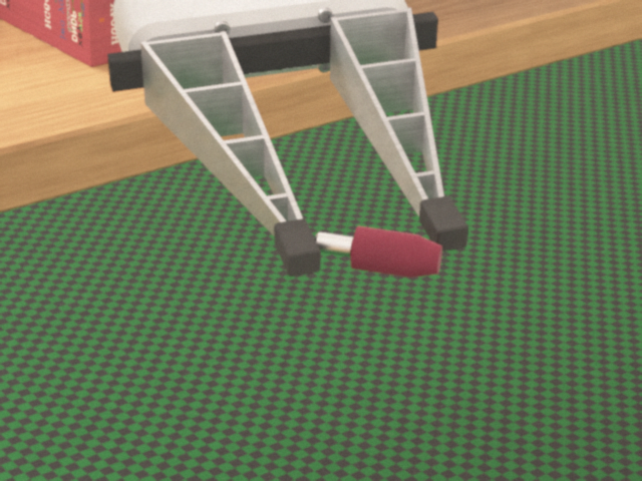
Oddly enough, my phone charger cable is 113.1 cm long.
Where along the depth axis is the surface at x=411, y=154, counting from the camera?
About 282.2 cm.
